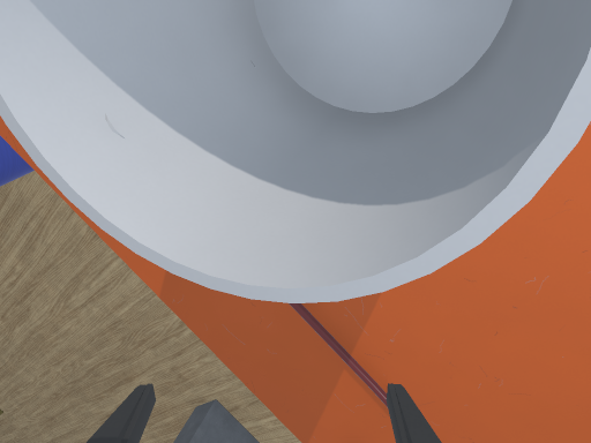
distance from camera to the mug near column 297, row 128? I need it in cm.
13
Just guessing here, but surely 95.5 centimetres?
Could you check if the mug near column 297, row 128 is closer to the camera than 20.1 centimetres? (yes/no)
Yes.
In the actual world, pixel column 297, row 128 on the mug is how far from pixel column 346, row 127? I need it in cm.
1.8
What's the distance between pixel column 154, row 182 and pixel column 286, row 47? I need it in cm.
8.8
